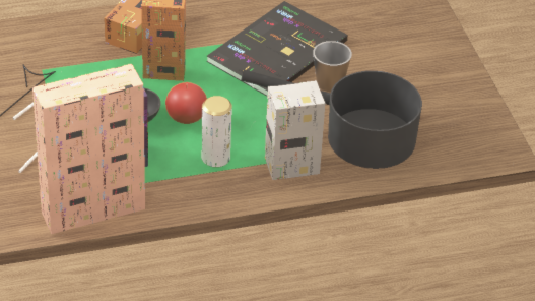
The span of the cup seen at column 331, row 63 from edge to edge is 0.07 m.
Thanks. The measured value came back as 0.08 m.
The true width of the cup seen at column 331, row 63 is 0.08 m.
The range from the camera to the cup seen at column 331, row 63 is 3.83 m.
